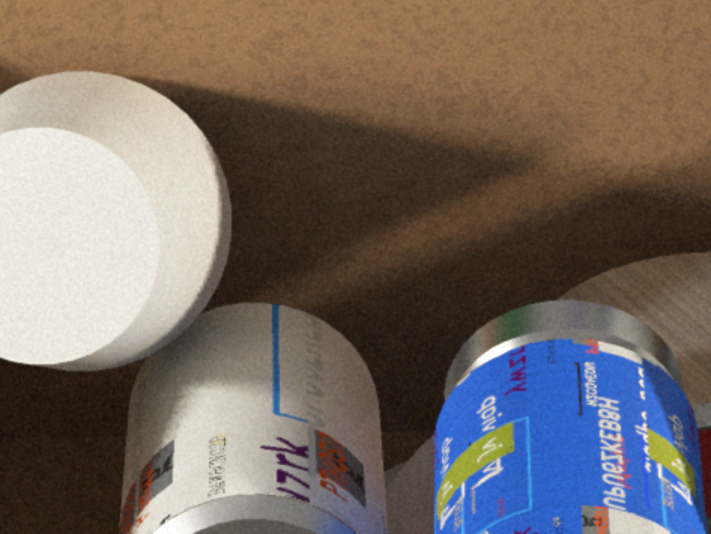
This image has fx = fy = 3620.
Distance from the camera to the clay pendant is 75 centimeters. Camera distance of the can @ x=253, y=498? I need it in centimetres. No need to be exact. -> Maybe 85 centimeters.
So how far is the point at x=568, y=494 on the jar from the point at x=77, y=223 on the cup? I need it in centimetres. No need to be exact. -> About 13 centimeters.
